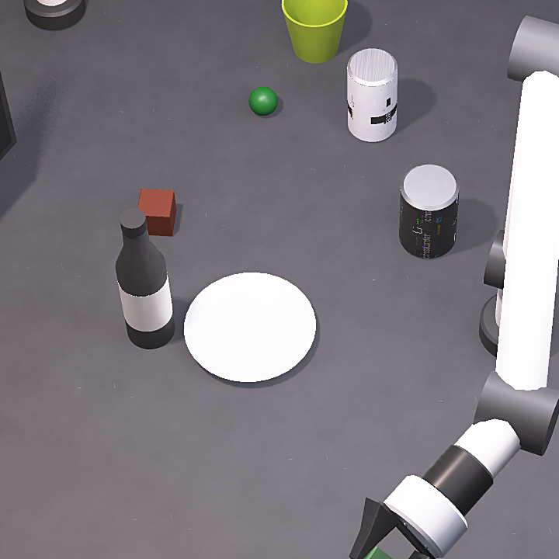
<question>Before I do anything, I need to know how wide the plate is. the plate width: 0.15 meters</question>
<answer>0.15 meters</answer>
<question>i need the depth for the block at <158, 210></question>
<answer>2.2 meters</answer>
